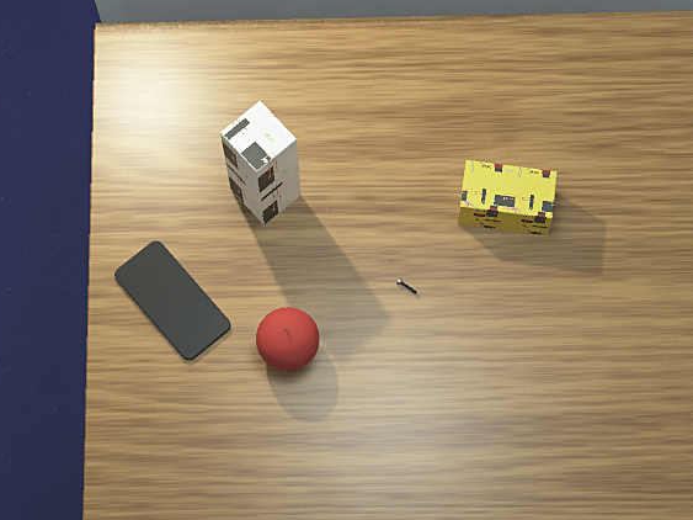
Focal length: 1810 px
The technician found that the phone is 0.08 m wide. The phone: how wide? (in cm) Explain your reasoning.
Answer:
Physical size = 8.0 cm (from the question)
Answer: 8.0 cm
